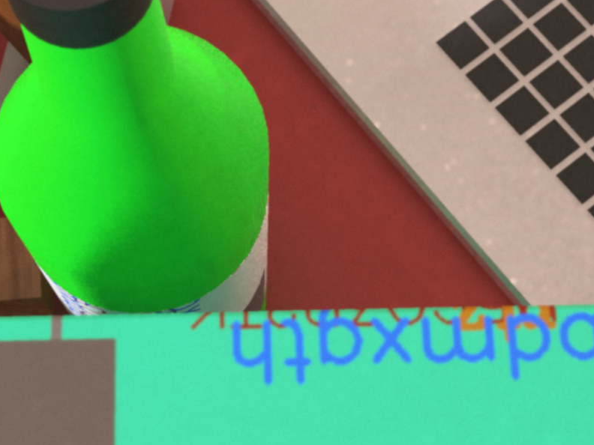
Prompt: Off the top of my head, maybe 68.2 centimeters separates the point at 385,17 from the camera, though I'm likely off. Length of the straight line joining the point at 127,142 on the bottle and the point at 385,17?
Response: roughly 27.6 centimeters

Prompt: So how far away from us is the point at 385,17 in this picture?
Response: roughly 54.9 centimeters

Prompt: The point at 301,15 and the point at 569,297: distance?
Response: roughly 16.4 centimeters

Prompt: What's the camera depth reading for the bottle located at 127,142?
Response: roughly 29.3 centimeters

